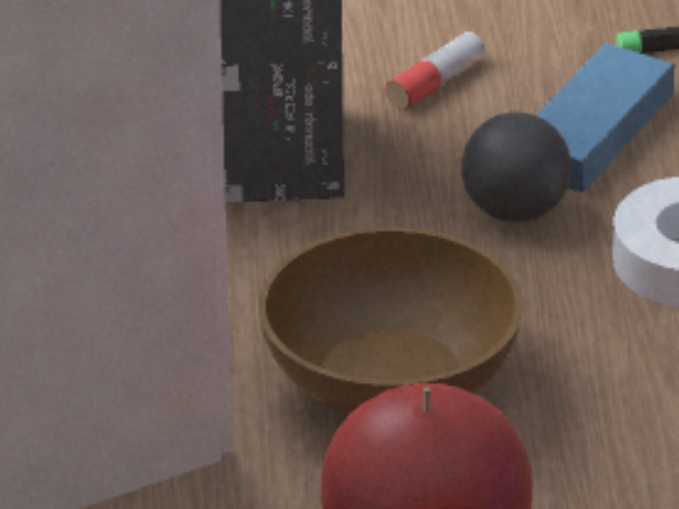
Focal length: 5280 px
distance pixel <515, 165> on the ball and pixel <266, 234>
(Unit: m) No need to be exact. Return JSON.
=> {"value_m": 0.1}
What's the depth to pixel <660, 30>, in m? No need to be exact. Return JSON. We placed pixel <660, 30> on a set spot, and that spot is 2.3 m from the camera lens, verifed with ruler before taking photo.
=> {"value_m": 2.3}
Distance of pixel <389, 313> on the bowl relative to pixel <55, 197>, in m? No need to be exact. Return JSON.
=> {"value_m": 0.2}
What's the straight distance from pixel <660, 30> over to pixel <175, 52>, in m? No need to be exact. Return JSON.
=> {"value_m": 0.4}
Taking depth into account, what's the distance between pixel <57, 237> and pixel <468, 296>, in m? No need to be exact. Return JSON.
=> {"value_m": 0.2}
